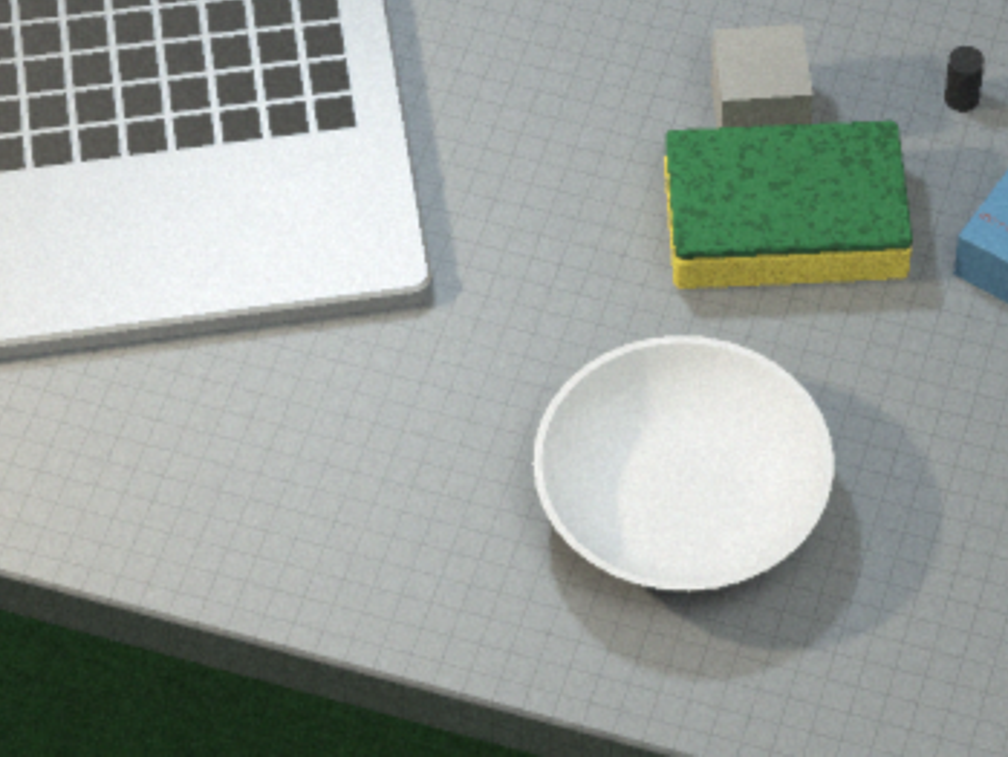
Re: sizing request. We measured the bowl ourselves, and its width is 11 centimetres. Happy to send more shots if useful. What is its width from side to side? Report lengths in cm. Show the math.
Real size = 11.0 cm (from the question)
No estimate is needed, so the answer is 11.0 cm.
